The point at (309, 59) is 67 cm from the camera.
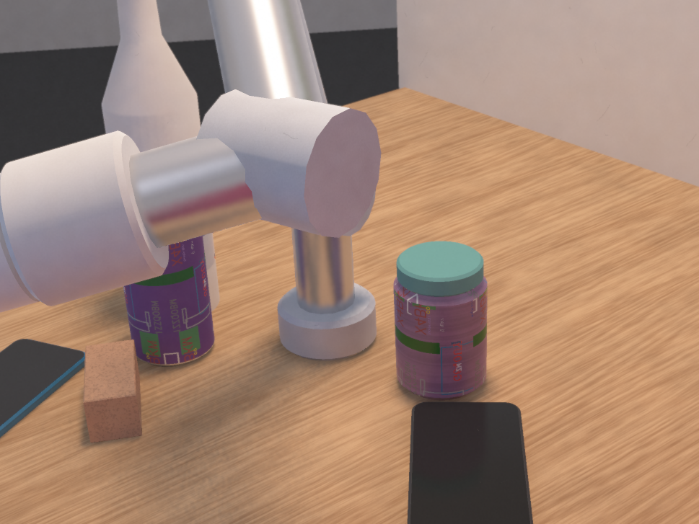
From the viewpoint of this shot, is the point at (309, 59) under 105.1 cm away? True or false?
true
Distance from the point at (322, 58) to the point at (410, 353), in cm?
~371.8 cm
